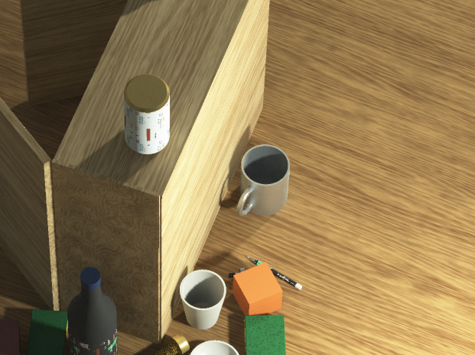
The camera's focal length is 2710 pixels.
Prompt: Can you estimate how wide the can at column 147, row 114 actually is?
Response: roughly 0.06 meters

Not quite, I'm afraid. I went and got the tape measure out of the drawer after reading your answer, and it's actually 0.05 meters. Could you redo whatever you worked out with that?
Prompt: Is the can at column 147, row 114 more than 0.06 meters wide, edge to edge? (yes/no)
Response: no

